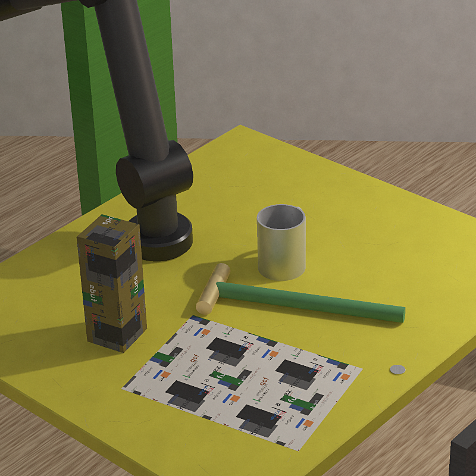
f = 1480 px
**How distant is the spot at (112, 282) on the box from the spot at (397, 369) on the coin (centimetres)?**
Around 45 centimeters.

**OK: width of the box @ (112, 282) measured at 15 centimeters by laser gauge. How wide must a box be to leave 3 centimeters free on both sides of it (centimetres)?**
It works out to 21 centimeters.

